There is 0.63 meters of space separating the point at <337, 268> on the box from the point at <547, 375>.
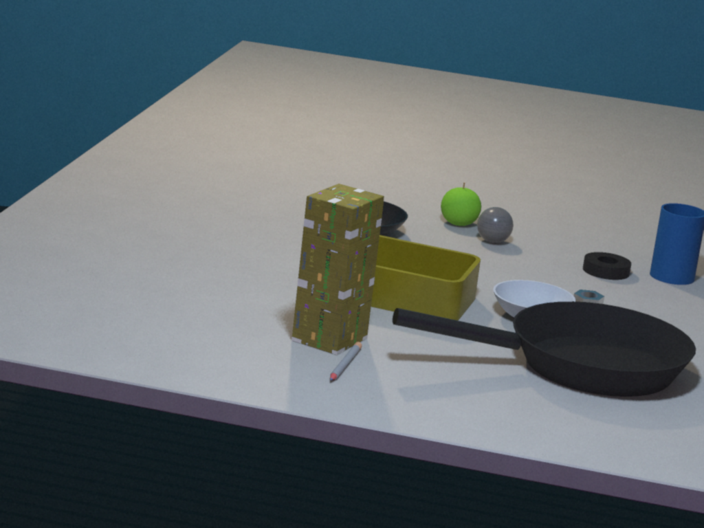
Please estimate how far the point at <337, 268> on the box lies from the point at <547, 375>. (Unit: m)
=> The stated value is 0.63 meters.
